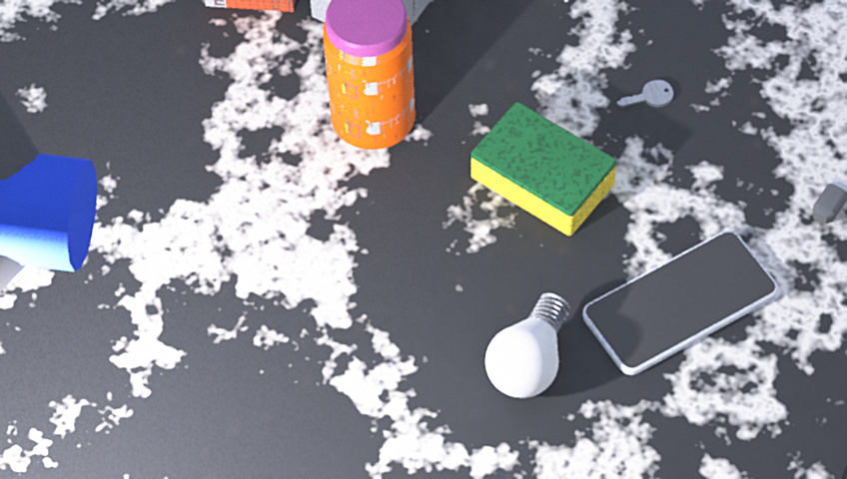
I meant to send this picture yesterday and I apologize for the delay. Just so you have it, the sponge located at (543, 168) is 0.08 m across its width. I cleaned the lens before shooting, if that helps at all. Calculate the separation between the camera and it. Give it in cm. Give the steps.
Real span ≈ 8.0 cm (given)
Endpoints: (520, 206), (566, 130)
Span in the image = sqrt((566 - 520)^2 + (206 - 130)^2) = 89 px
Focal length ≈ 2510 px
Distance = focal length * real span / span in the image = 2510 * 8.0 / 89 = 225.6 cm
